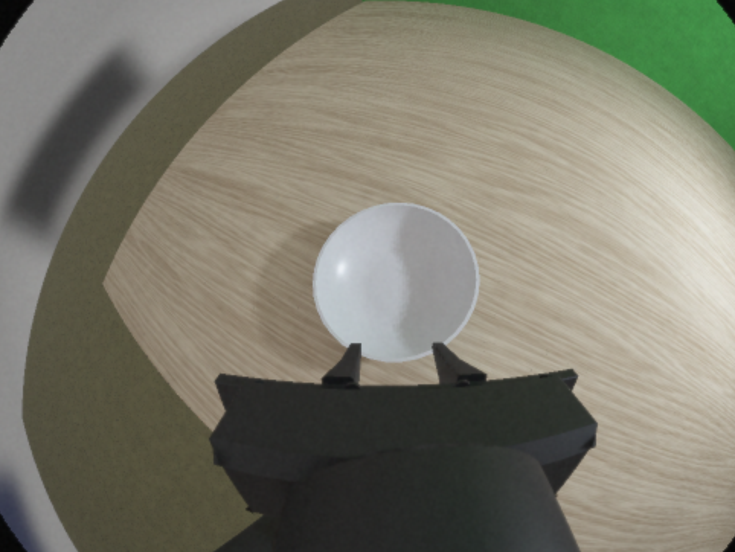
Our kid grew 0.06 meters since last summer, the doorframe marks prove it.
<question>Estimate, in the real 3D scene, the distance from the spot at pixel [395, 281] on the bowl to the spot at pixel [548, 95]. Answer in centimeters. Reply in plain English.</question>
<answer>Around 42.7 cm, point to point.</answer>
